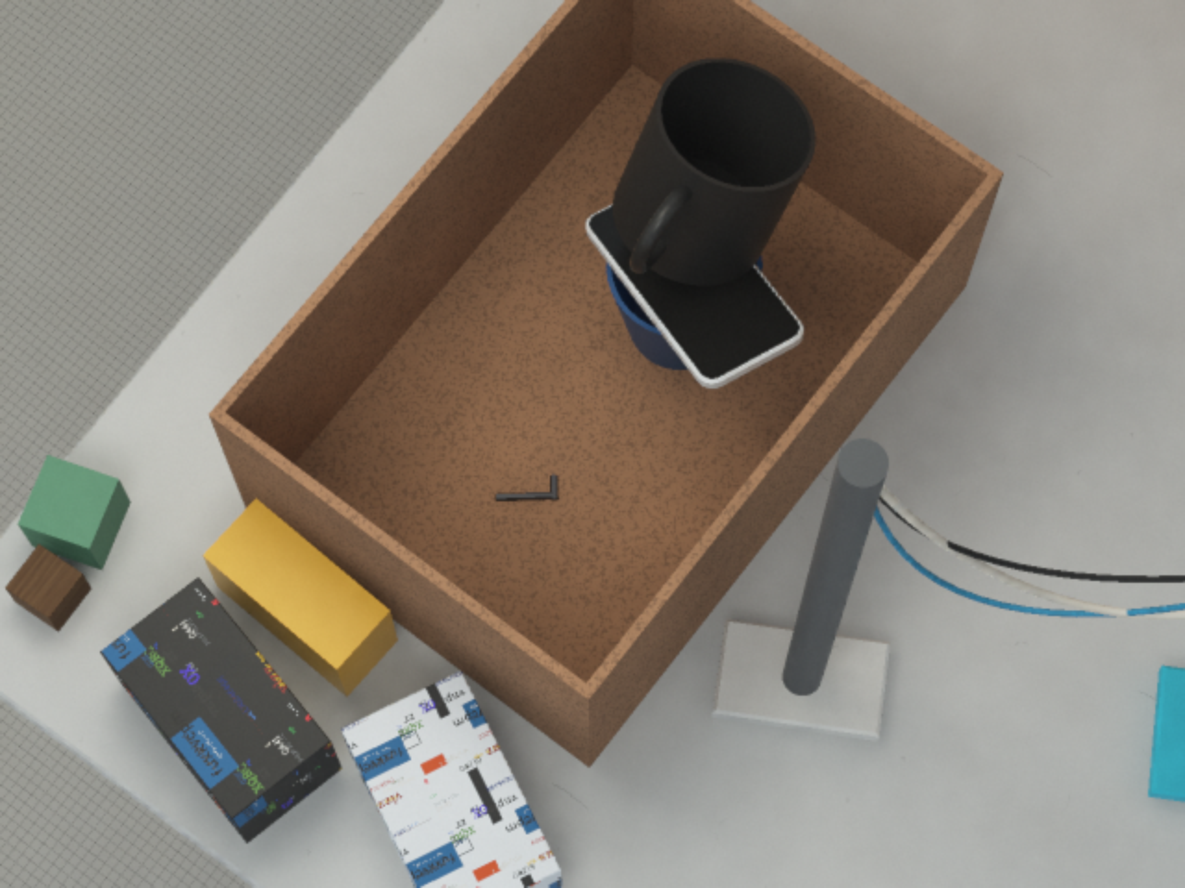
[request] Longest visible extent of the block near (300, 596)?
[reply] 0.12m
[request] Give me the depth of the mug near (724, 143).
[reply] 1.61m
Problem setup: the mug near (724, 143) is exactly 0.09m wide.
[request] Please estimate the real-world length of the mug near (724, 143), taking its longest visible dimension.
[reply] 0.13m
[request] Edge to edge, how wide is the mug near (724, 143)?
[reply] 0.09m
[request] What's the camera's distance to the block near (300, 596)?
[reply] 1.62m
